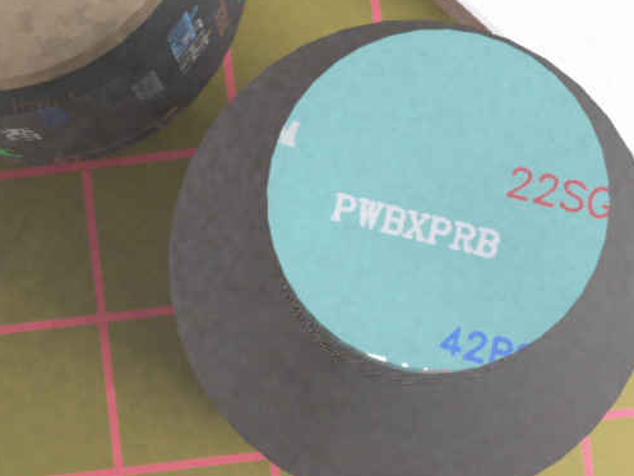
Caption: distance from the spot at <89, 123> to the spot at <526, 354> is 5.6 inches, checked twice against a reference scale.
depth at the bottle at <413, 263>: 9.2 inches
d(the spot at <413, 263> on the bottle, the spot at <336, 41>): 3.7 inches
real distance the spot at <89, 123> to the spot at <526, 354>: 5.6 inches
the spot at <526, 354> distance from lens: 11.3 inches
